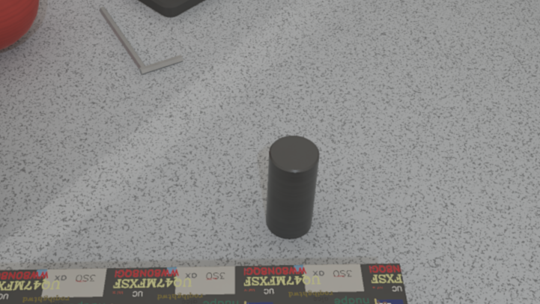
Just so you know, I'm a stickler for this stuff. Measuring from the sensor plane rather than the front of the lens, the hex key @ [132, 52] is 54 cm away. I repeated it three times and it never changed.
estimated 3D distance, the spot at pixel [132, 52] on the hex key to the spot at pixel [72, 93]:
5.7 cm.
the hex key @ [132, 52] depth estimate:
54 cm.
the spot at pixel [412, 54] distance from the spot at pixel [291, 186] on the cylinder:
21 cm.
